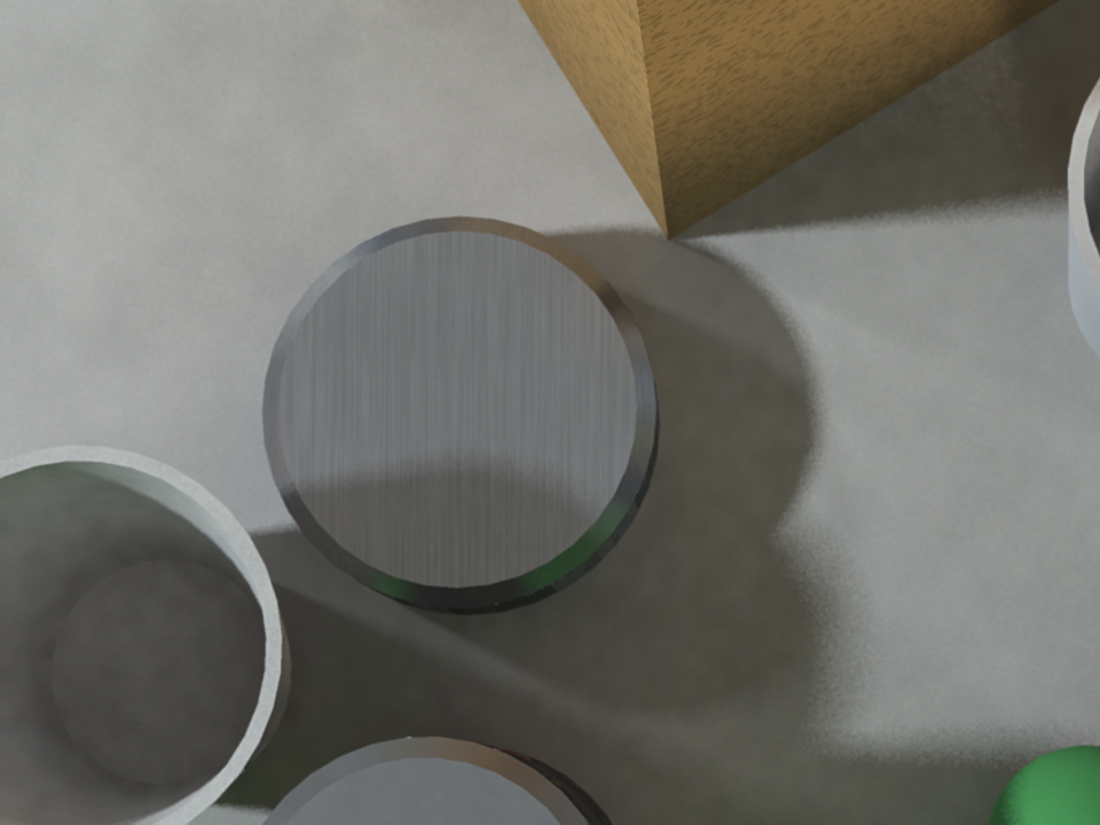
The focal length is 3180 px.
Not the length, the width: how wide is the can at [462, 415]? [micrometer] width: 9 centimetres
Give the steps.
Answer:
Physical size = 9.0 cm (as stated)
There's nothing to calculate: the width is 9.0 cm.
